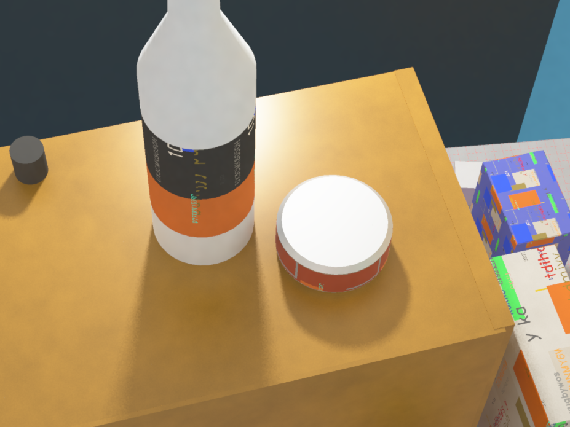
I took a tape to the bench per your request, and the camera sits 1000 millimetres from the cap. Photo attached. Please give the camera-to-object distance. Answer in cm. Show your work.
Depth ≈ 100.0 cm (from the question)
Answer: 100.0 cm
